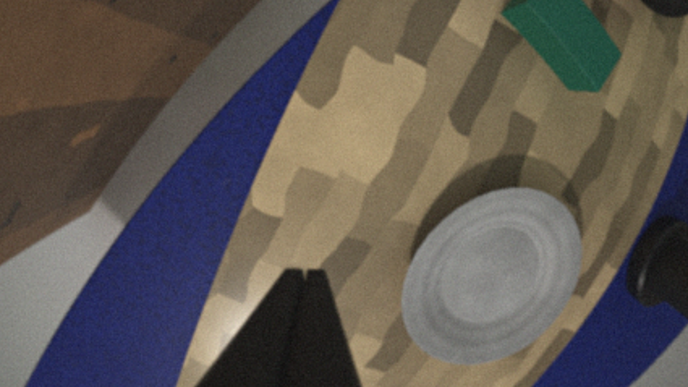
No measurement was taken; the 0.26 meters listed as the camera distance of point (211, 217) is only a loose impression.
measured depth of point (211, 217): 0.227 meters
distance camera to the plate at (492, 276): 0.241 meters
